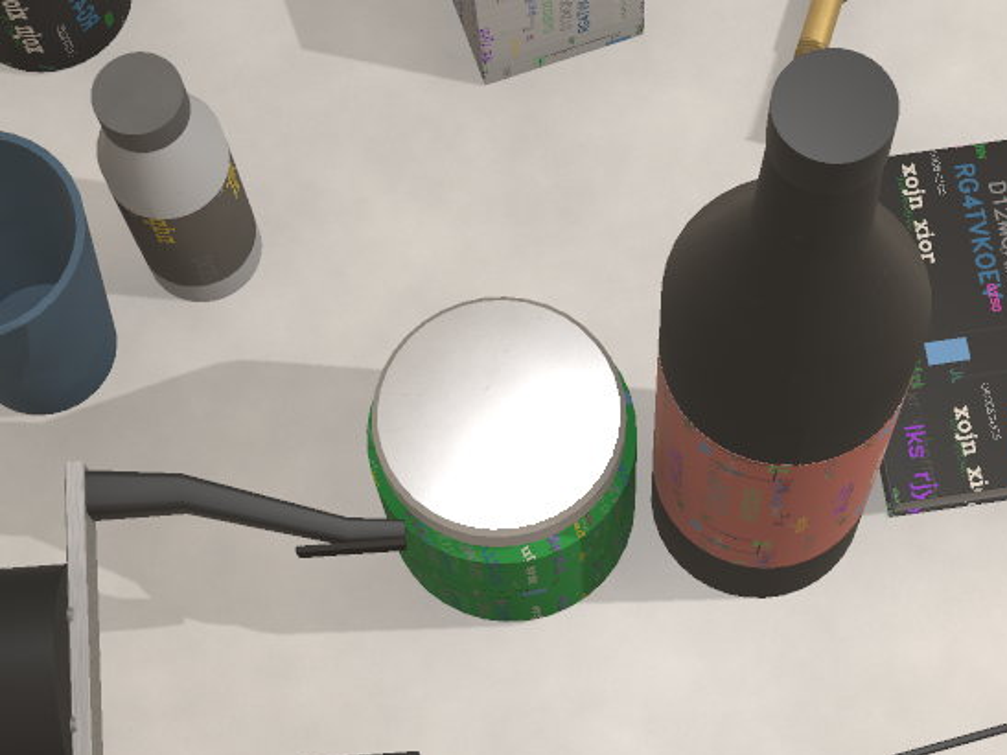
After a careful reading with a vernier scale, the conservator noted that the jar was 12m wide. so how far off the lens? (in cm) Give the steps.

12m can't be right, so I'll go by the picture.
Real size ≈ 8.6 cm
Opposite edges: (369, 459), (636, 459)
Apparent size = 636 - 369 = 267 px
Focal length ≈ 2200 px
Depth = focal length × real size / apparent size = 2200 × 8.6 / 267 = 70.9 cm
